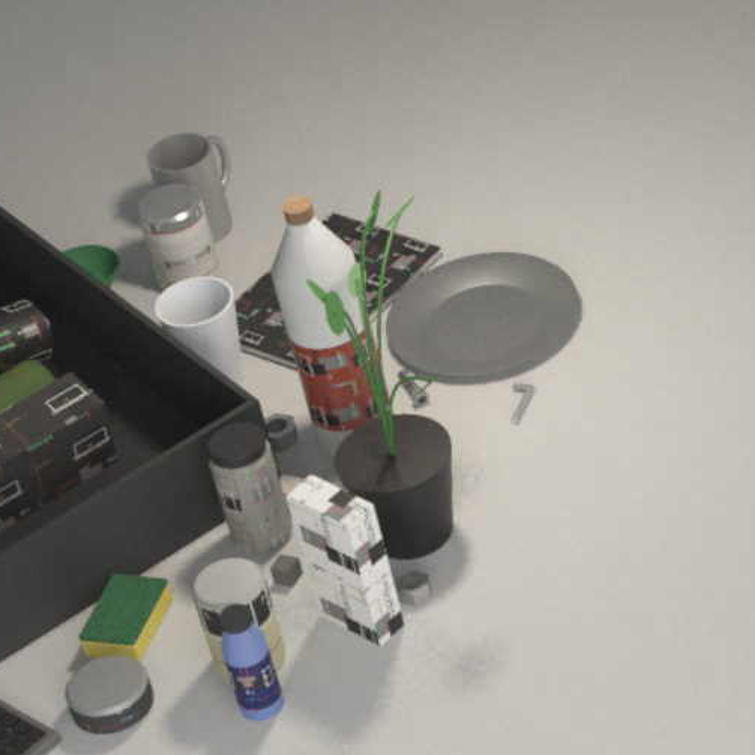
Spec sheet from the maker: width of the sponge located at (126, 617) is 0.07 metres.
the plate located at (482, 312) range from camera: 4.01 metres
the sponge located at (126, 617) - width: 0.07 metres
